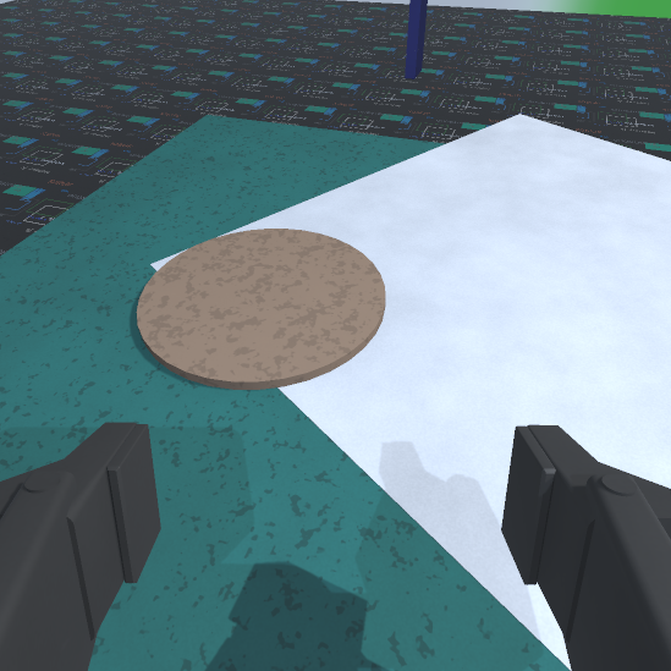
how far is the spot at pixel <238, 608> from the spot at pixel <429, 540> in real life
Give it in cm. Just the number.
5.2
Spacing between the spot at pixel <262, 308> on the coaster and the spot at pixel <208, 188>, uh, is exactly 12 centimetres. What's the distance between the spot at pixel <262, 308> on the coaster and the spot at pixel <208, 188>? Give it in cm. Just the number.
12
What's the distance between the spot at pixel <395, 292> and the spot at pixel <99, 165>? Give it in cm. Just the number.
208.9
